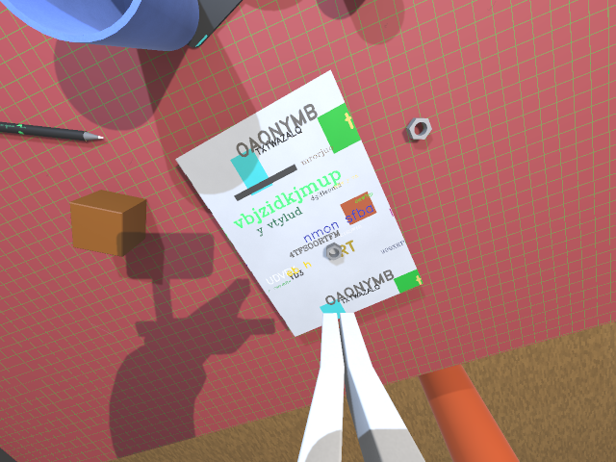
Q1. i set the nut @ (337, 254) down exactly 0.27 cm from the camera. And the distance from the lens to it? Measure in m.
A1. That 0.27 cm doesn't fit this picture. I'd estimate 0.265 meters.

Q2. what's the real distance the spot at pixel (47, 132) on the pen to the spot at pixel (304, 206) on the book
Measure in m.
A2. 0.216 meters

